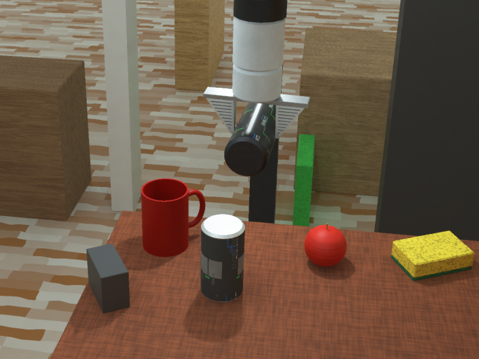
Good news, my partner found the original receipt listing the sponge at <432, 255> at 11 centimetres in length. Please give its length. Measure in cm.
11

